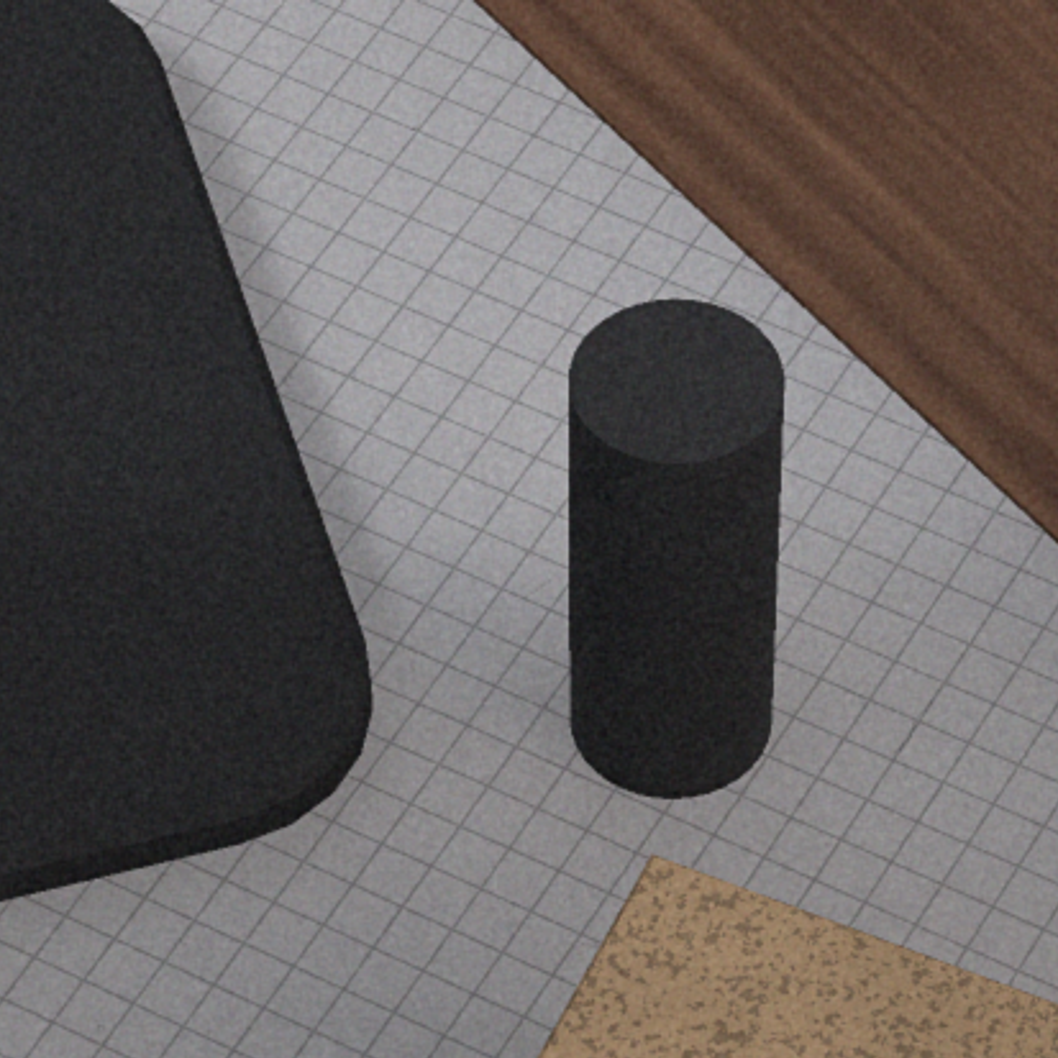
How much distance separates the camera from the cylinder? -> Maybe 84.1 centimeters.
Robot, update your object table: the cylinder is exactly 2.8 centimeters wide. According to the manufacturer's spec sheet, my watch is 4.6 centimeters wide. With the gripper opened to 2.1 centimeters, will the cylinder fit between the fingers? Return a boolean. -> false
